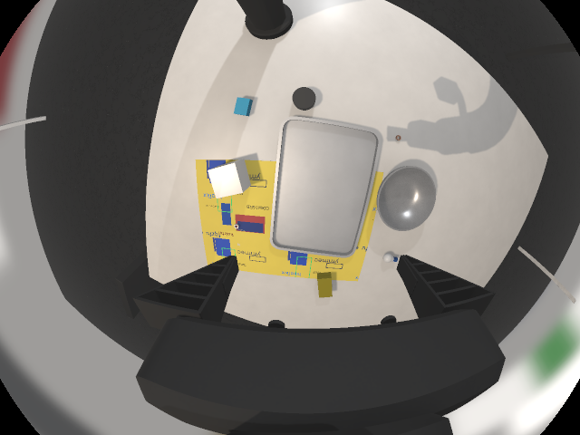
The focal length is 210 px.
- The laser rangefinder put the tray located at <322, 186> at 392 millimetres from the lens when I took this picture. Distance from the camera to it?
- Using the given value, 392 millimetres.
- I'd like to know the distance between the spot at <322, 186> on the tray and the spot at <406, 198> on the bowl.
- It comes to 182 millimetres.
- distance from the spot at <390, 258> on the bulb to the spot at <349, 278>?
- It comes to 113 millimetres.
